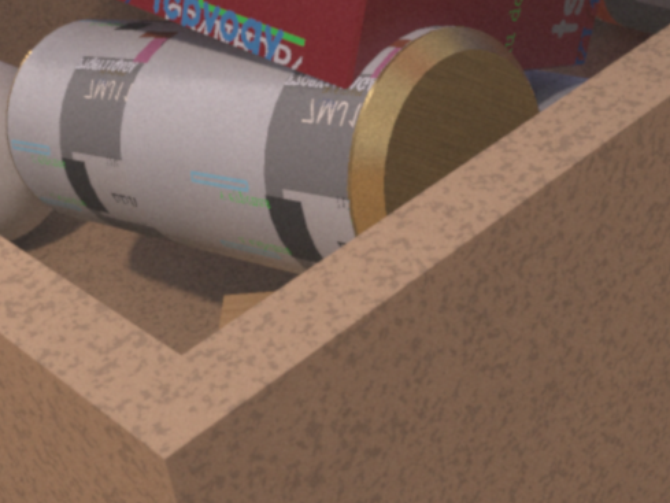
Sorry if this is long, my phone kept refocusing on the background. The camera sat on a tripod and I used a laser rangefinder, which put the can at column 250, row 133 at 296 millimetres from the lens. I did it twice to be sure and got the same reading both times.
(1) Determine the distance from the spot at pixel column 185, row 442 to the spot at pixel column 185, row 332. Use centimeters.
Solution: 24.5 cm
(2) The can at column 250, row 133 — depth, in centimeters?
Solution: 29.6 cm
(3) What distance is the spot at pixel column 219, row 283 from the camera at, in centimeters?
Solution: 43.5 cm
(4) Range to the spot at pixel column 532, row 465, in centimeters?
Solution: 23.9 cm
